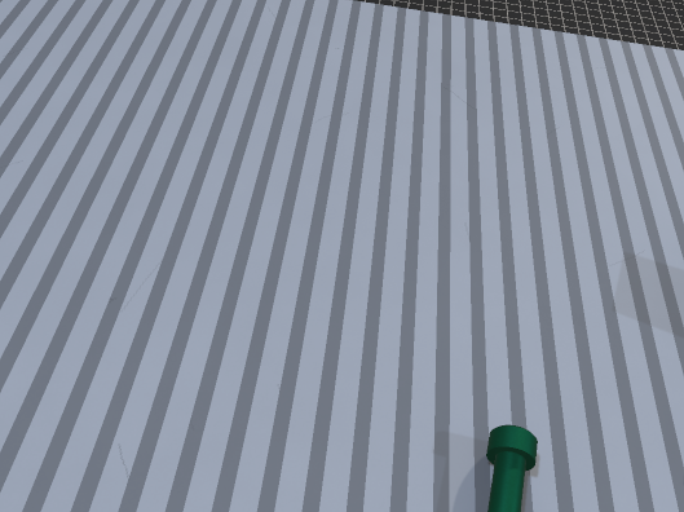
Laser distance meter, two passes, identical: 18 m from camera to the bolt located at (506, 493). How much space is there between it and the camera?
18 m can't be right. It looks like about 0.209 m.

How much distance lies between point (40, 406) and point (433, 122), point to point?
0.217 m

